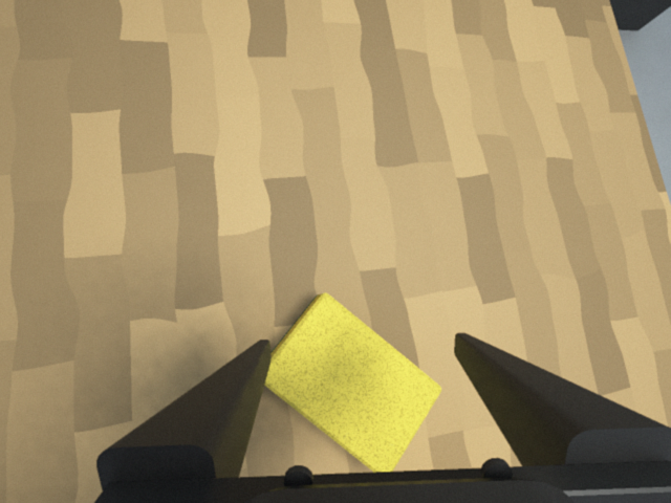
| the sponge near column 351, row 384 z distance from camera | 0.18 m |
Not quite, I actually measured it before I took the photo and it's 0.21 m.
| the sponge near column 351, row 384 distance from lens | 0.21 m |
